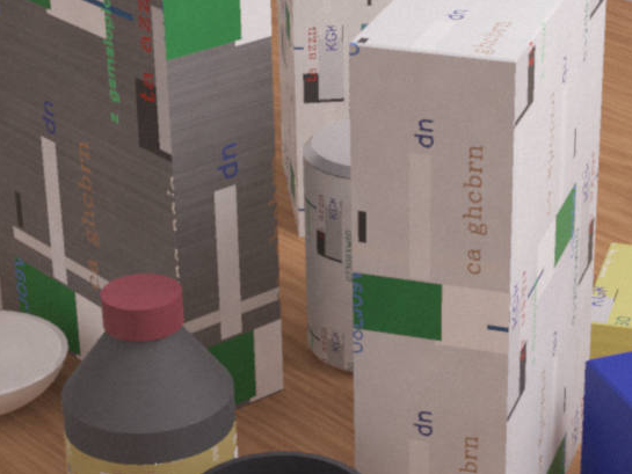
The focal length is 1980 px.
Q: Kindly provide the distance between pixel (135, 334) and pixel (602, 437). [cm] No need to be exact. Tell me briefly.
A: Around 21 cm.
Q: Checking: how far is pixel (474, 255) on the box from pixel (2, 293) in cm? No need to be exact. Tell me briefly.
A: Roughly 37 cm.
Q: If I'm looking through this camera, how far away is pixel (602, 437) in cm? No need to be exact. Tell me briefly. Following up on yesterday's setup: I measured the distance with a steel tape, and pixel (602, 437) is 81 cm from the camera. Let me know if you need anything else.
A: The answer is 81 cm.
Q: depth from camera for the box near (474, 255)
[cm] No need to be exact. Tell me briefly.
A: Depth: 71 cm.
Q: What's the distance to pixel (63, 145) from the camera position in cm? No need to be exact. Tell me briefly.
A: It's 92 cm away.
